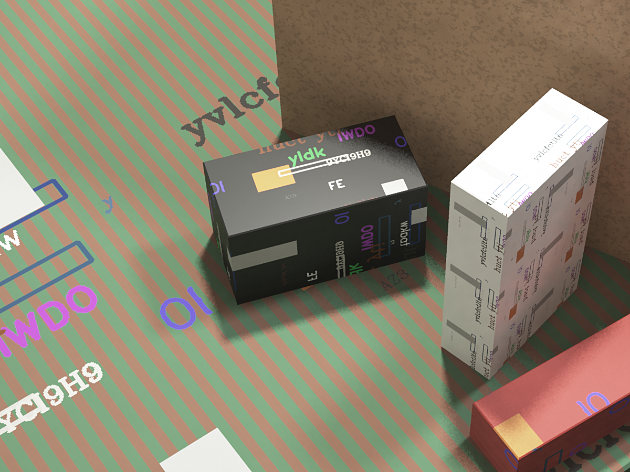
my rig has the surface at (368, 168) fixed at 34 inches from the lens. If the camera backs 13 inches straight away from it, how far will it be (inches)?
47 inches.
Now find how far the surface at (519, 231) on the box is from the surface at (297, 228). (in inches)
About 6.2 inches.
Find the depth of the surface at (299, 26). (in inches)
About 35.3 inches.
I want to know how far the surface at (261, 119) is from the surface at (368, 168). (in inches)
About 6 inches.
